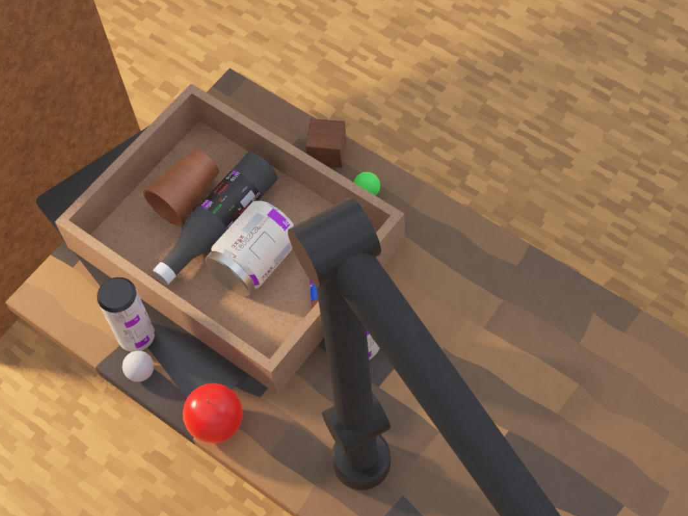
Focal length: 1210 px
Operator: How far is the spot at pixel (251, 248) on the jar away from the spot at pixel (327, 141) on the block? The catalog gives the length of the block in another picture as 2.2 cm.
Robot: 22.6 cm.
